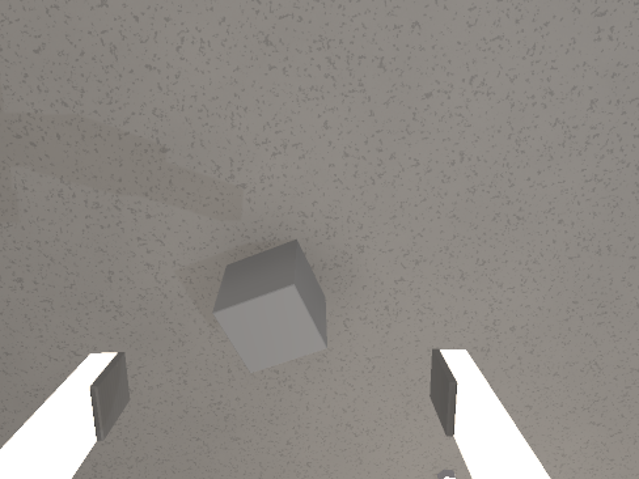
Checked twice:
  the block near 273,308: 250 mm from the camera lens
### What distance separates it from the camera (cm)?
25 cm

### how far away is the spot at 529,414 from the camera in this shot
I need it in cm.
approx. 35.3 cm

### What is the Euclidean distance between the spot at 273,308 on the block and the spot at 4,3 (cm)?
approx. 18.8 cm

